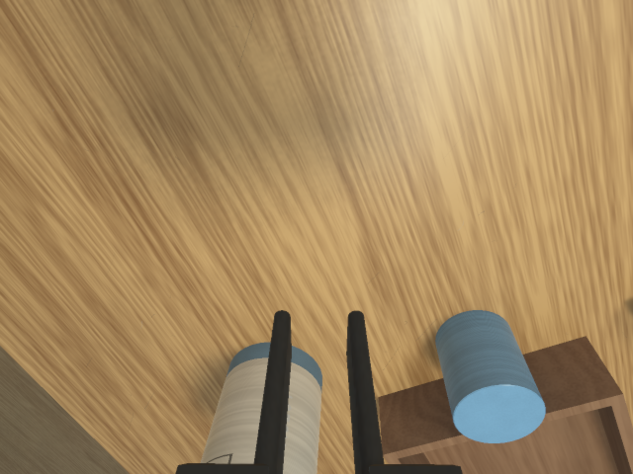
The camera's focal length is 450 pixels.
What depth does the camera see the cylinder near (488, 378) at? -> 241 mm.
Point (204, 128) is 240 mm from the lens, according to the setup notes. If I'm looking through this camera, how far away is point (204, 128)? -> 240 mm.
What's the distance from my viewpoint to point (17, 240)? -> 285 mm.
